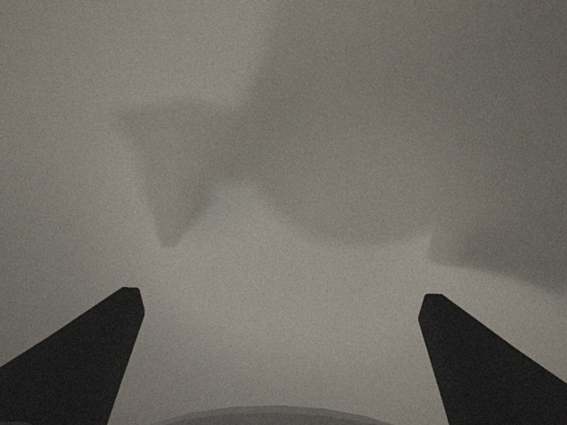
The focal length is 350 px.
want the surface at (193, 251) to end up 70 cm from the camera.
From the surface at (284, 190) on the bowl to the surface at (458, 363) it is 6 cm.
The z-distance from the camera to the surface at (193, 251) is 12 cm.
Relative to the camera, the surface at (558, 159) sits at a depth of 8 cm.
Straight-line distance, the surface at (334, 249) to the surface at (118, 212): 7 cm.
